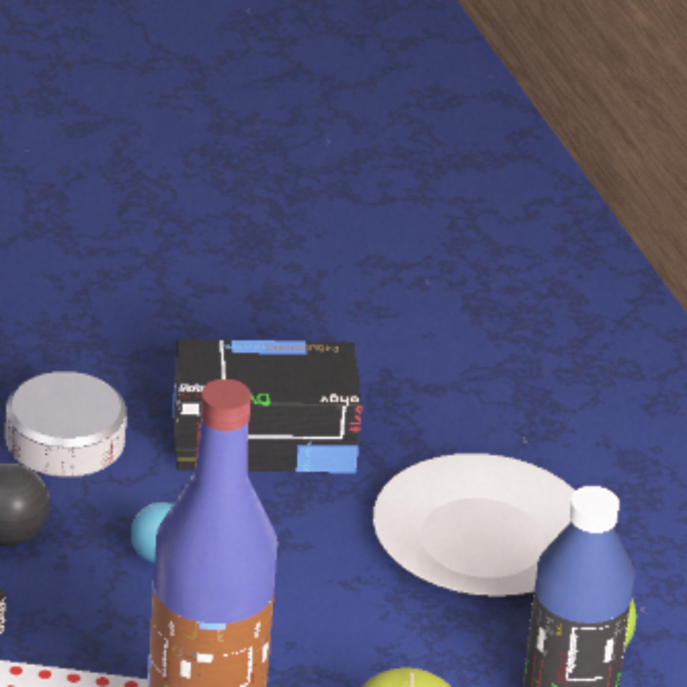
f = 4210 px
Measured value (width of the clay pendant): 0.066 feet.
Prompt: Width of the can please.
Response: The can: about 0.3 feet.

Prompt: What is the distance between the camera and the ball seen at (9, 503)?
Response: It's roughly 9.4 feet from the lens.

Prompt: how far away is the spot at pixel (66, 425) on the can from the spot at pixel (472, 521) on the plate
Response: 1 foot

